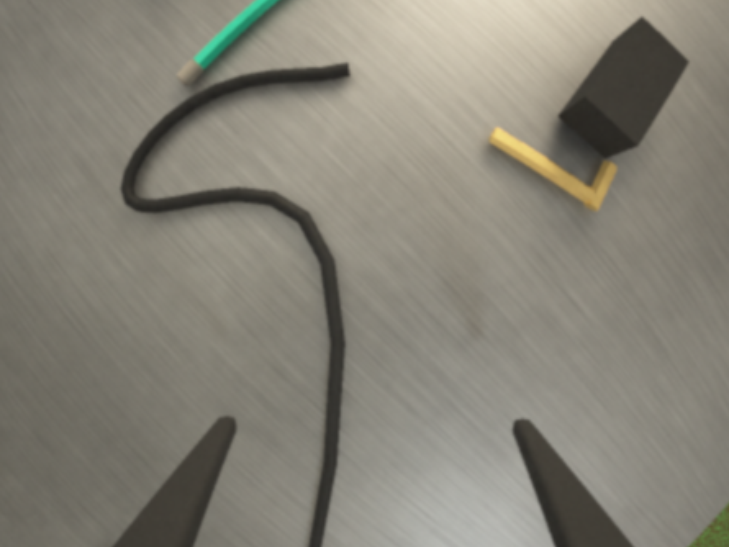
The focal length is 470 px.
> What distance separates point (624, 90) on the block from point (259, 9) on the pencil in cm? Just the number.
15
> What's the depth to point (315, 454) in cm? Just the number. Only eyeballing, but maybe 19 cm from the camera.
18.4
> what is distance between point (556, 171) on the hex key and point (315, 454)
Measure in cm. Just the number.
15.3
